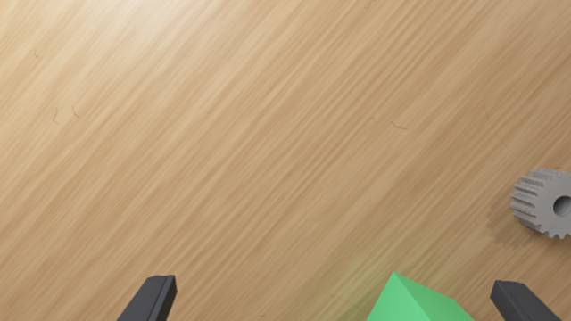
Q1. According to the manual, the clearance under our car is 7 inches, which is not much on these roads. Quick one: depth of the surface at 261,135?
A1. Around 8.7 inches.

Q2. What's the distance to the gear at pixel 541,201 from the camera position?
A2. Around 8.4 inches.

